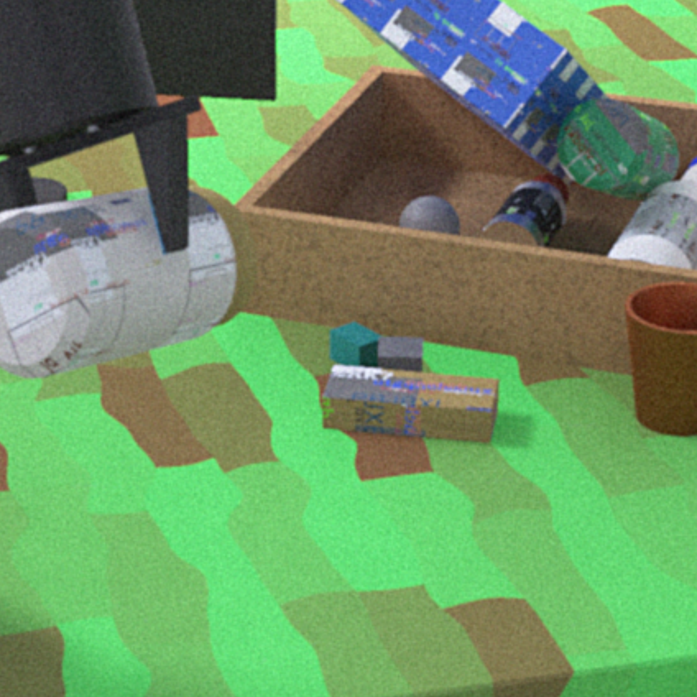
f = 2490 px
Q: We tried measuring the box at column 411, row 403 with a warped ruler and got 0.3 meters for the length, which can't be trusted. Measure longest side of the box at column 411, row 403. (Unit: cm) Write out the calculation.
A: Depth ≈ 152.3 cm
Edges: (323, 396), (496, 411)
Apparent size = √((496 - 323)² + (411 - 396)²) = 174 px
Actual size = depth · apparent size / focal length = 152.3 · 174 / 2490 = 10.6 cm
